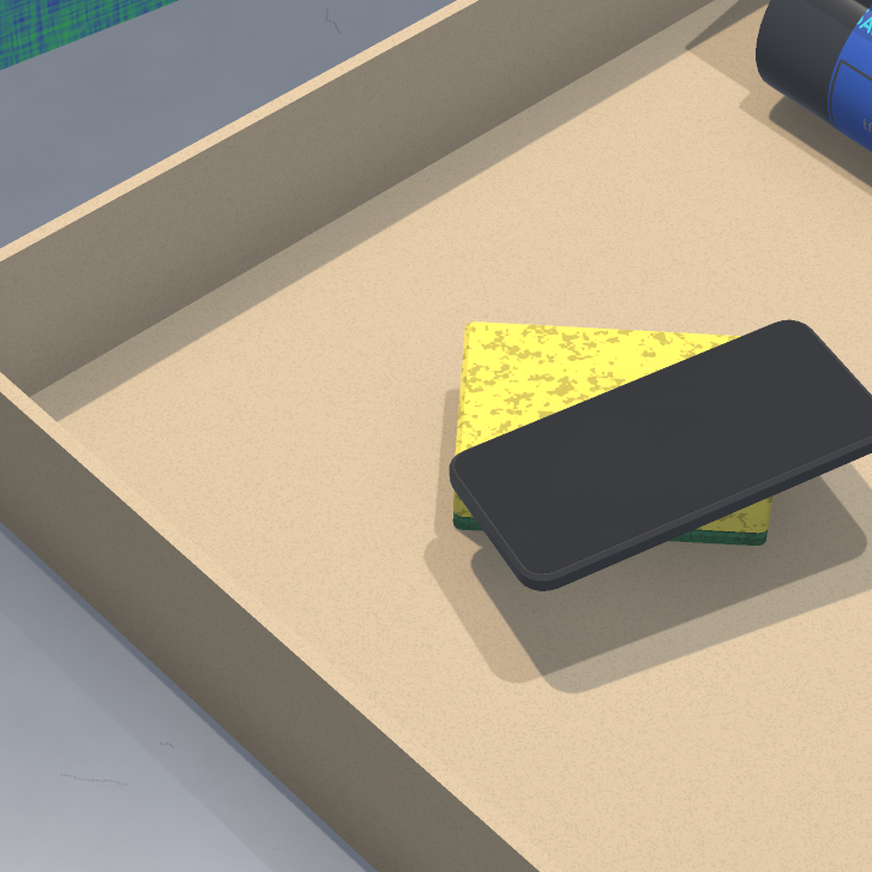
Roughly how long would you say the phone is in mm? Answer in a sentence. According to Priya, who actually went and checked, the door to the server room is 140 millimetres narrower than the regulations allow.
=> It's about 146 millimetres long.
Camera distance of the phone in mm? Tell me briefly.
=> 989 millimetres.
